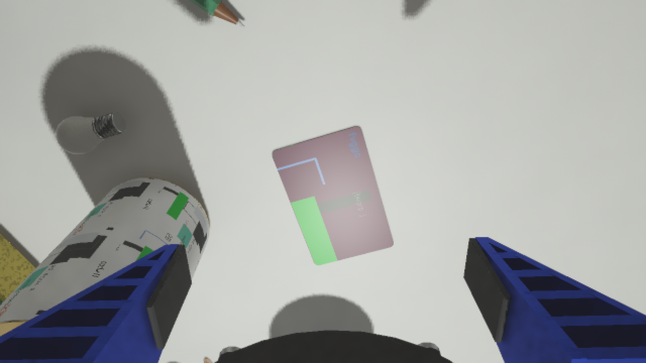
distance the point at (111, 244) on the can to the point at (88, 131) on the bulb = 6.9 centimeters
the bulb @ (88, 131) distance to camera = 22 centimeters
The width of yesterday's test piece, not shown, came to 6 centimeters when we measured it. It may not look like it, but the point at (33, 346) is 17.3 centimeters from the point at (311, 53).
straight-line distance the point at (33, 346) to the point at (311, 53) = 17.3 centimeters
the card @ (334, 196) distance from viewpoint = 25.6 centimeters
